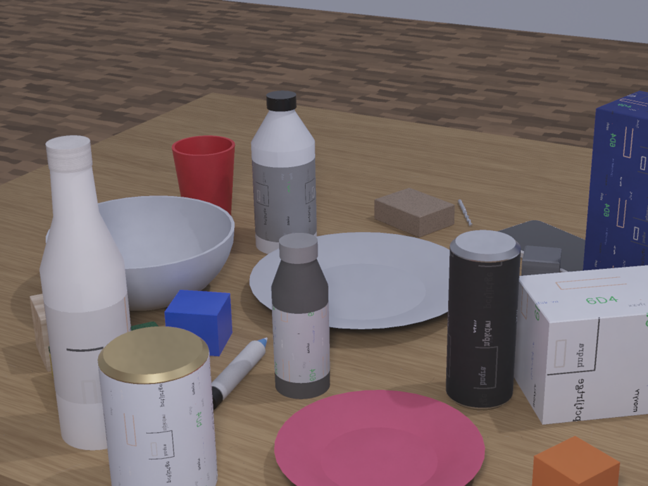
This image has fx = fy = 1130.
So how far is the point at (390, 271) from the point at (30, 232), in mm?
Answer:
405
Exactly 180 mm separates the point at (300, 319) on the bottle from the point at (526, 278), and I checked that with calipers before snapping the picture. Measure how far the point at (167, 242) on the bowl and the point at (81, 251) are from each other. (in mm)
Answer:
347
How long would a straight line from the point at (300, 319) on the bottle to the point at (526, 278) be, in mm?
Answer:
180
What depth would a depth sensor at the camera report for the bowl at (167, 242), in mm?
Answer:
1122
